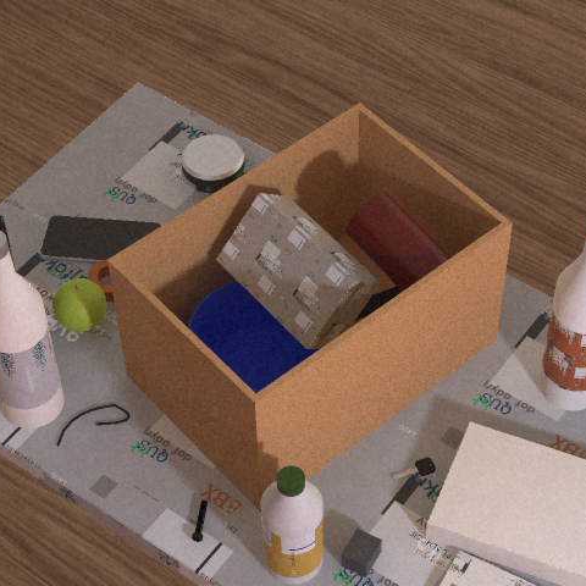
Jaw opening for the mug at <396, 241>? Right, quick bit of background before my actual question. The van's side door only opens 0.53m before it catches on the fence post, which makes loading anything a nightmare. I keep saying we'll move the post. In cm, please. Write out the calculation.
Depth ≈ 182.6 cm
Opposite edges: (375, 262), (416, 222)
Size in pixels = √((416 − 375)² + (262 − 222)²) = 57 px
Focal length ≈ 1600 px
Physical size = depth × size in pixels / focal length = 182.6 × 57 / 1600 = 6.5 cm
